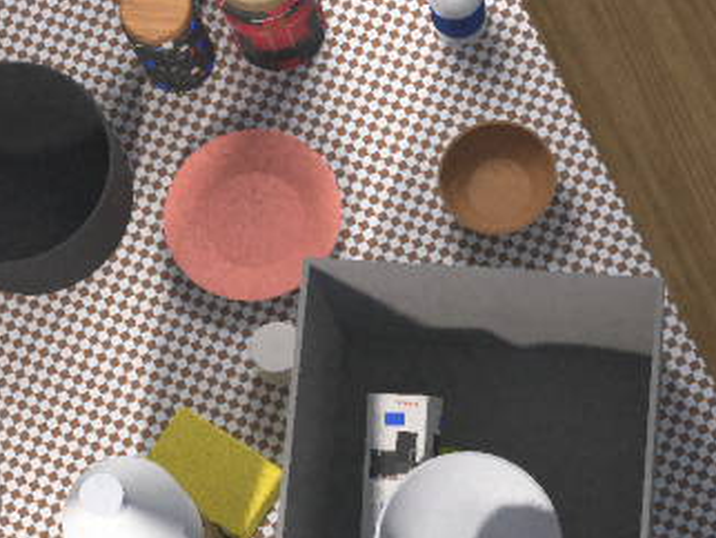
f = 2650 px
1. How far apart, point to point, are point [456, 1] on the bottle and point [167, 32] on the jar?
0.23 metres
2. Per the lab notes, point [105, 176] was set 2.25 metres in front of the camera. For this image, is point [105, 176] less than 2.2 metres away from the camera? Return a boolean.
false
